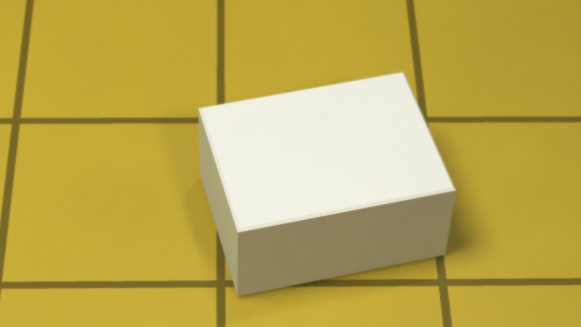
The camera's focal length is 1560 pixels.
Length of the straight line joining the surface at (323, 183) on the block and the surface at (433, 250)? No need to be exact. The straight-line distance between the surface at (323, 183) on the block and the surface at (433, 250) is 3cm.
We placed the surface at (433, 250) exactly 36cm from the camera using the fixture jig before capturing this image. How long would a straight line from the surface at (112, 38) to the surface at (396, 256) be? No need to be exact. The direct distance between the surface at (112, 38) and the surface at (396, 256) works out to 10cm.
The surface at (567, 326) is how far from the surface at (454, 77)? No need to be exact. The Euclidean distance from the surface at (454, 77) to the surface at (567, 326) measures 8cm.
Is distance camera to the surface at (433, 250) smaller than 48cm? Yes
